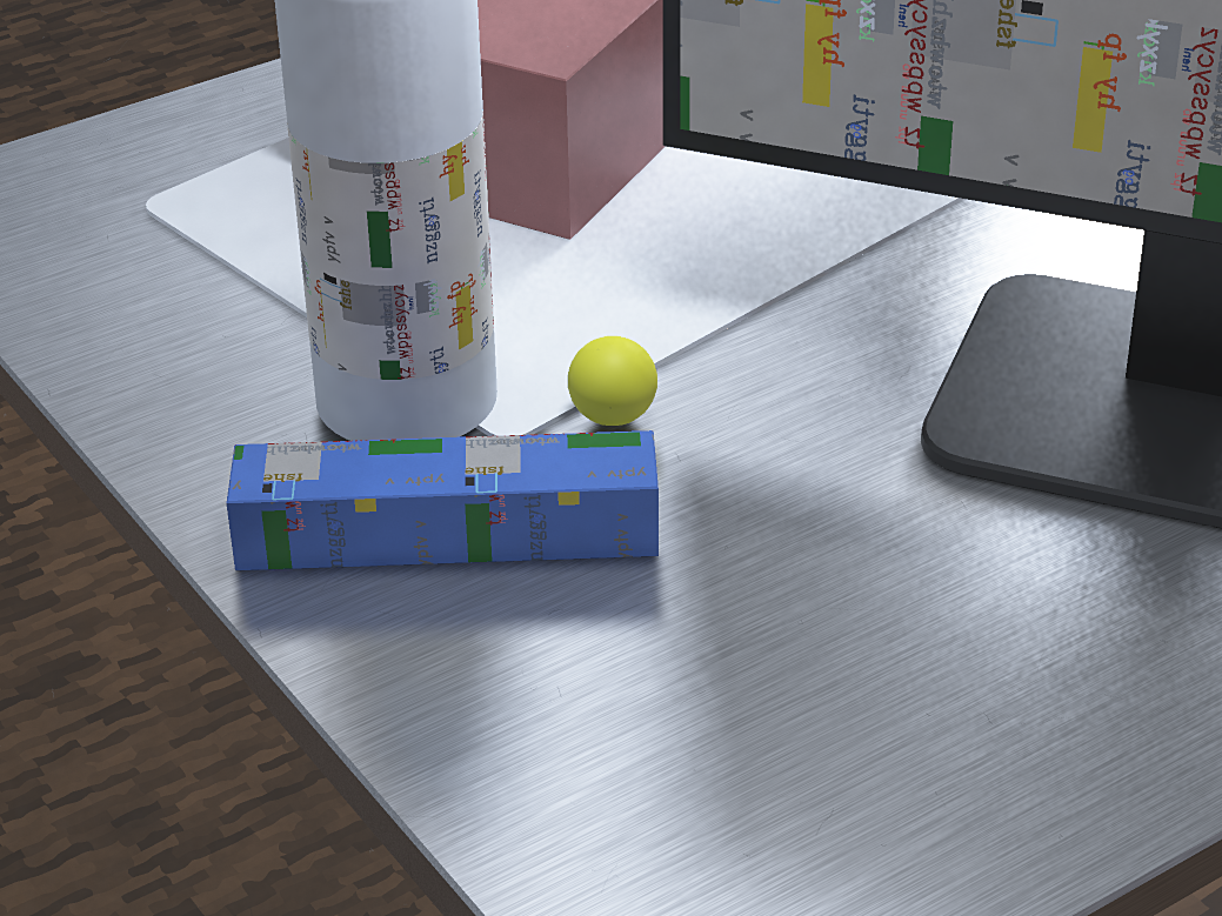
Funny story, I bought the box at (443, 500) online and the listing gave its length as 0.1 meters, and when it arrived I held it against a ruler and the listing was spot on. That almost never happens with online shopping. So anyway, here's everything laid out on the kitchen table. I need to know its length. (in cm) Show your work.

Real span ≈ 10.0 cm (from the question)
Answer: 10.0 cm
